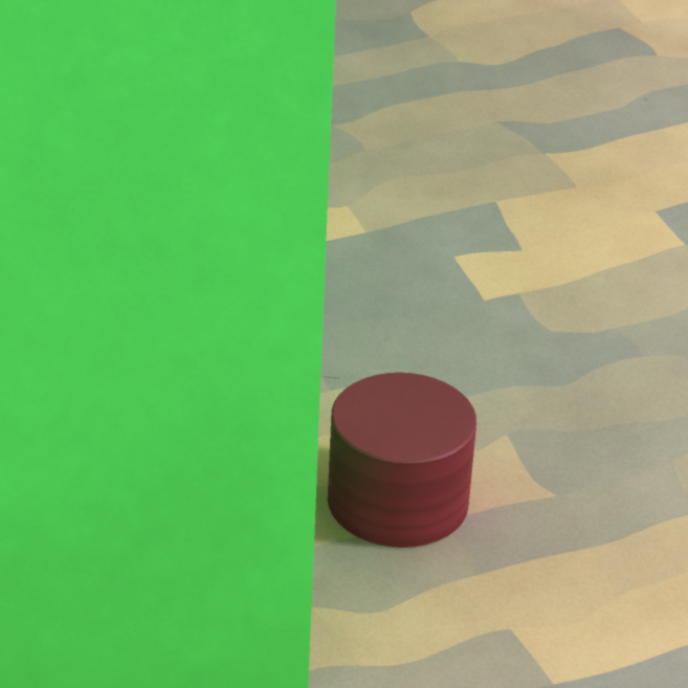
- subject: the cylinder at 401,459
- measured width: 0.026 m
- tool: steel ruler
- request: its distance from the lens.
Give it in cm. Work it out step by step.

True span = 2.6 cm, as given
Endpoints: (329, 456), (472, 463)
Apparent span = sqrt((472 - 329)^2 + (463 - 456)^2) = 143 px
Focal length ≈ 2160 px
Depth = focal length * true span / apparent span = 2160 * 2.6 / 143 = 39.3 cm
